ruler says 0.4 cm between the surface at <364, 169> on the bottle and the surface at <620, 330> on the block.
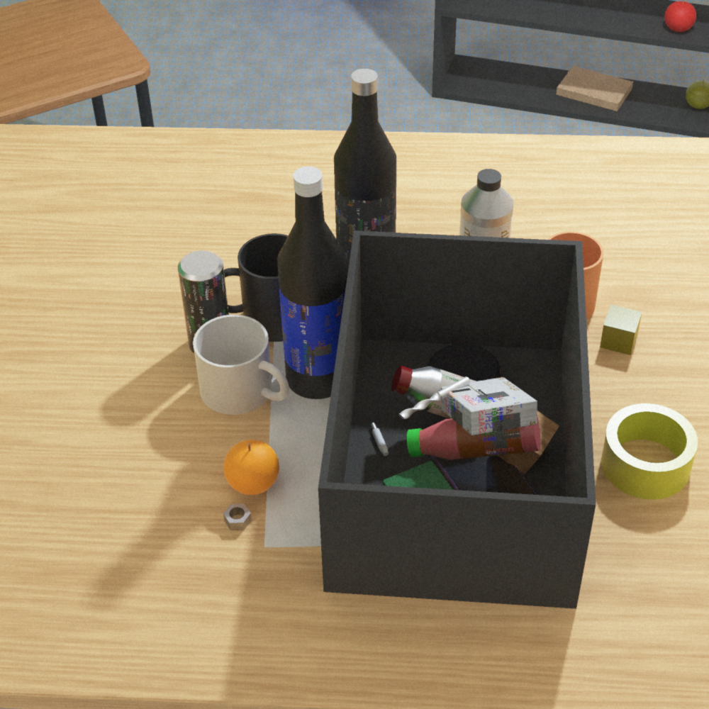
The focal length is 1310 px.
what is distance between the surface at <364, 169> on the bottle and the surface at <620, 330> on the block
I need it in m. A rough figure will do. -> That 0.4 cm doesn't fit this picture. I'd estimate 0.4 m.
